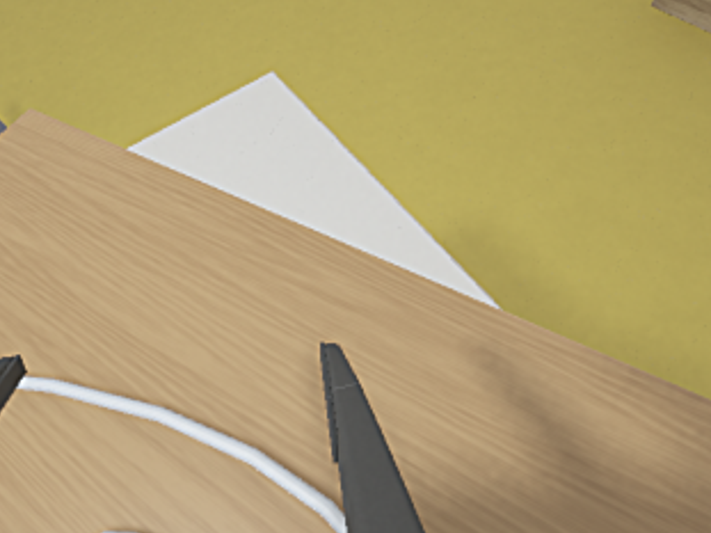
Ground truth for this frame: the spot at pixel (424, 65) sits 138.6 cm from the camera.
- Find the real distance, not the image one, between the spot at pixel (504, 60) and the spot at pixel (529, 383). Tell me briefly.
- Straight line: 136.7 cm.
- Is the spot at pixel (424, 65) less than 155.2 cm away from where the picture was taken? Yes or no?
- Yes
